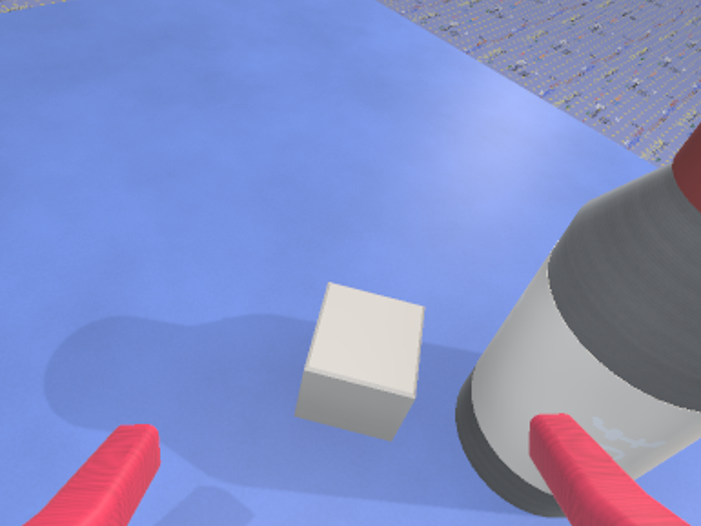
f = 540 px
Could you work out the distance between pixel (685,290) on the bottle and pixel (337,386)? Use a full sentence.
In the real scene, pixel (685,290) on the bottle and pixel (337,386) are separated by 80 millimeters, point to point.

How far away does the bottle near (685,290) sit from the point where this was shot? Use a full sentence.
The bottle near (685,290) sits 89 millimeters from the camera.

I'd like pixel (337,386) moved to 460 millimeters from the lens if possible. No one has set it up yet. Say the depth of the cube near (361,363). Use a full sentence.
The camera sees the cube near (361,363) at a depth of 137 millimeters.

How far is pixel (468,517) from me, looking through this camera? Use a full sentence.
Pixel (468,517) sits 147 millimeters from the camera.

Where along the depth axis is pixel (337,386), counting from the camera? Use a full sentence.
Measured from the camera, pixel (337,386) is 138 millimeters away.

